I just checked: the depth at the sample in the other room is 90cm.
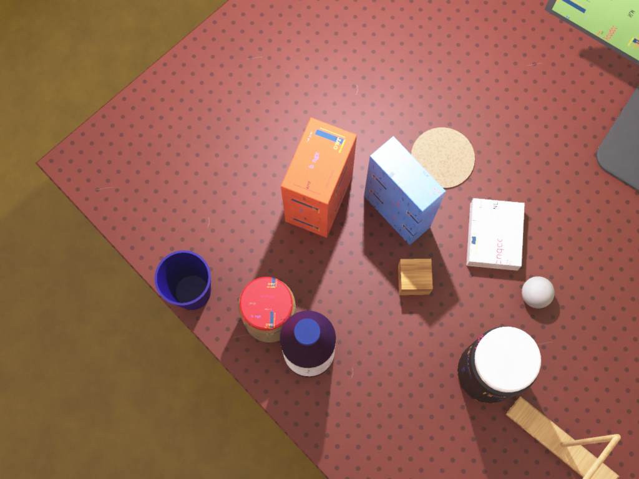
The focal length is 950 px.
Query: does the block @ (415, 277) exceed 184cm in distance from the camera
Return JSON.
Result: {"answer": false}
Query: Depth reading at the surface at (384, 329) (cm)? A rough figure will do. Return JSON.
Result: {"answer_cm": 128}
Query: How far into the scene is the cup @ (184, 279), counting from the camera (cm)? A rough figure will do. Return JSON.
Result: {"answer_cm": 129}
